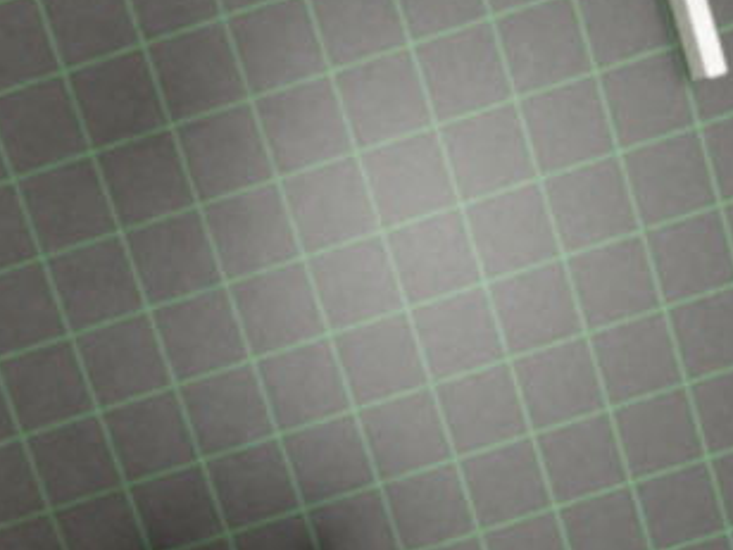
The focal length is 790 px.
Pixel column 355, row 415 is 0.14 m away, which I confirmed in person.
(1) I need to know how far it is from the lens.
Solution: 0.14 m
